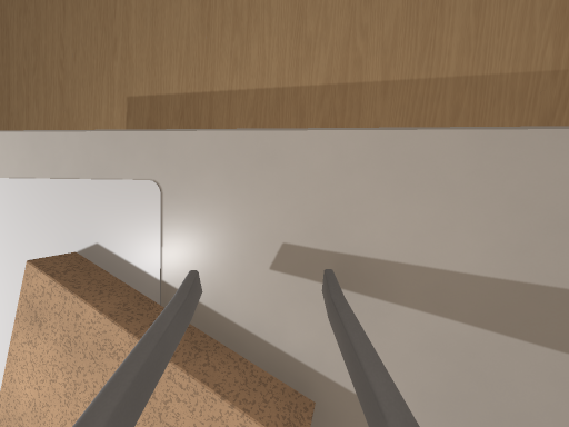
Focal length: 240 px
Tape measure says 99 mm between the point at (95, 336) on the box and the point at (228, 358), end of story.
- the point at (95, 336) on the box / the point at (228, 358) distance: 99 mm.
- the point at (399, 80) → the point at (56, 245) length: 942 mm.
